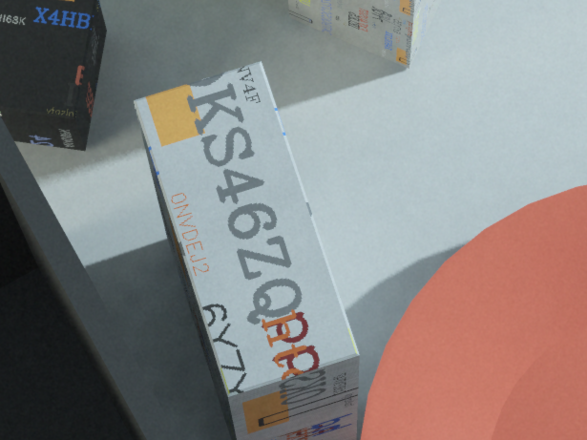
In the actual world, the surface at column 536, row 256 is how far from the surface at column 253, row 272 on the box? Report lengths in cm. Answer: Around 18.1 cm
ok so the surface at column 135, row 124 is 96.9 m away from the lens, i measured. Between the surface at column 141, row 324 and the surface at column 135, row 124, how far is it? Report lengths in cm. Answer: Around 7.5 cm
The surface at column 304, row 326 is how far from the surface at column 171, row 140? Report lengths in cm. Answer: Around 7 cm
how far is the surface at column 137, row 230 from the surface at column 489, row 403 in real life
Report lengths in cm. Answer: Around 14.1 cm
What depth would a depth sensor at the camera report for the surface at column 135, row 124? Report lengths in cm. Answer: About 96.9 cm, going by the photo. Is 96.9 m a typo?
